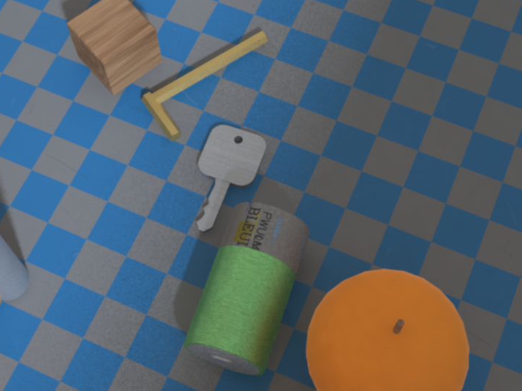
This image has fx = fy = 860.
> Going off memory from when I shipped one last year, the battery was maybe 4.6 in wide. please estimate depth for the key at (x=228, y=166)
15.1 in.
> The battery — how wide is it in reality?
1.3 in.
